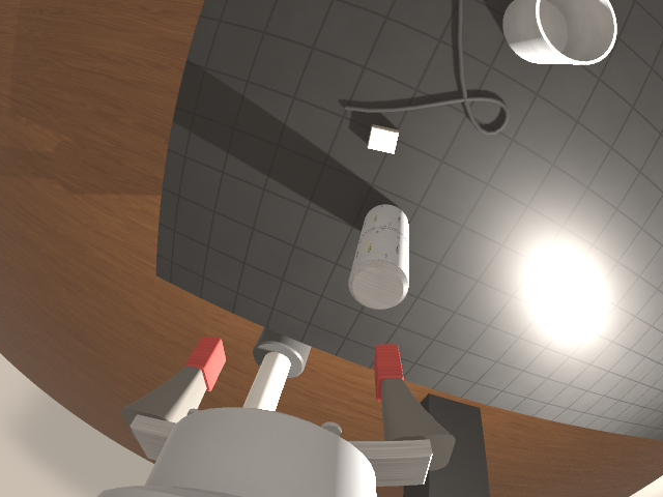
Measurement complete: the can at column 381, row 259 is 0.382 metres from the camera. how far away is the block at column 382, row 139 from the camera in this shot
0.459 metres

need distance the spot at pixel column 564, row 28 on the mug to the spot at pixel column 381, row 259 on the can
0.414 metres

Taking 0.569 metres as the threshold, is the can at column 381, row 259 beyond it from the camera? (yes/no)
no

